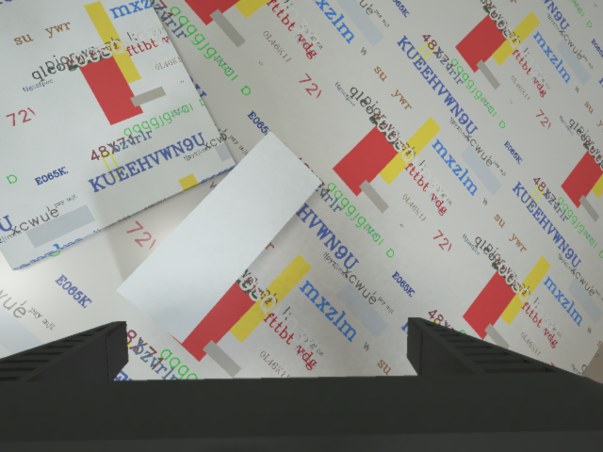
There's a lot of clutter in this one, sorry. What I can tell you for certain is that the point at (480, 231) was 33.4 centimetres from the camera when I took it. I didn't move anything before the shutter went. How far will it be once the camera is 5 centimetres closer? 28.4 centimetres
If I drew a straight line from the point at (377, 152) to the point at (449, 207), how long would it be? 7.6 centimetres
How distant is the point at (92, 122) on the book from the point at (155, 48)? 6.1 centimetres
